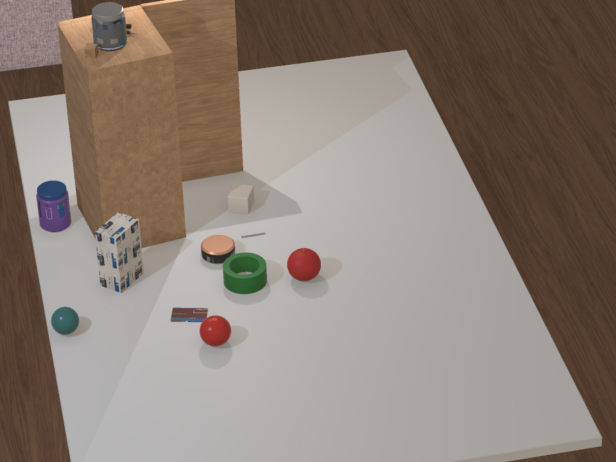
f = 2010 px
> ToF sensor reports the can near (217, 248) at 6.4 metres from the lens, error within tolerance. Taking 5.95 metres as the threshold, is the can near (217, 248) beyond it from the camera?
Yes
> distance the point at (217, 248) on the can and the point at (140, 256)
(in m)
0.25 metres
